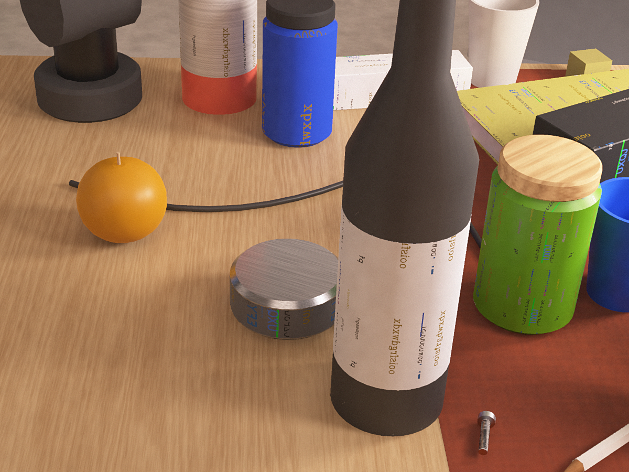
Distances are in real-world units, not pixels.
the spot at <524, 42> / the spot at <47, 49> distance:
2.06 meters
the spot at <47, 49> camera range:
2.83 meters
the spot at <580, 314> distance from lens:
0.75 meters
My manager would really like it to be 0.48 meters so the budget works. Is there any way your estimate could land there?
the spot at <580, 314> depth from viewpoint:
0.75 meters
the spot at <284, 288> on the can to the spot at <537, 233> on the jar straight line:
0.18 meters
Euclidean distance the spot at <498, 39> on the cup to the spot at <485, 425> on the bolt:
0.51 meters
